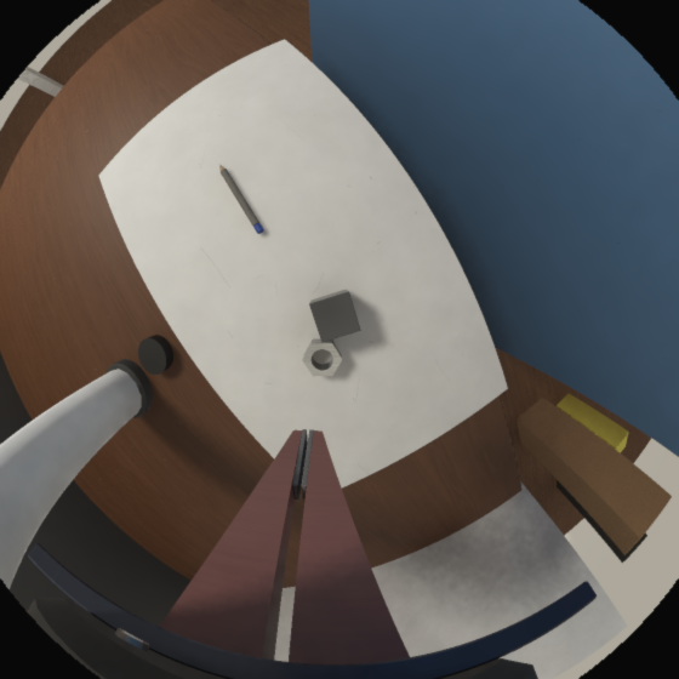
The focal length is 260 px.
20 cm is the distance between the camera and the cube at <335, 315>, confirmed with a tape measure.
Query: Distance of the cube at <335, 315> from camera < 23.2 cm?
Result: yep
